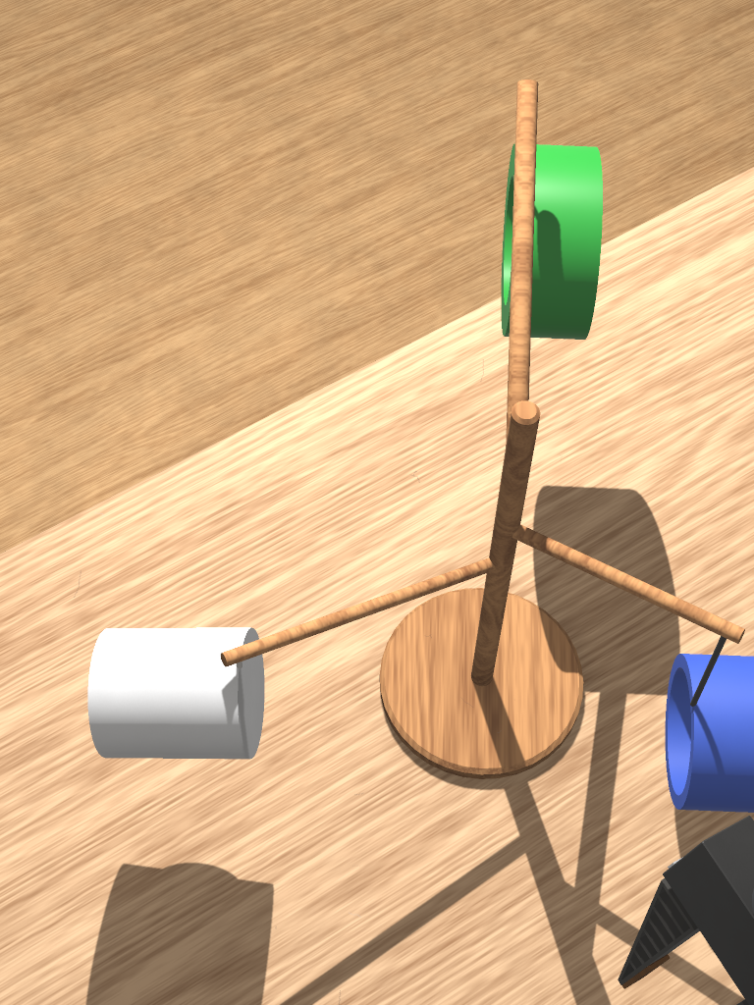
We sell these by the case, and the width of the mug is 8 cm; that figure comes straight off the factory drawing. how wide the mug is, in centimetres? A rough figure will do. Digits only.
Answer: 8
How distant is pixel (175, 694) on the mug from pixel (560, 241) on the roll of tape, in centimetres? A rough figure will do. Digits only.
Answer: 37
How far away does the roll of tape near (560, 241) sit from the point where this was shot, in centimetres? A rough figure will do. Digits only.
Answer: 100
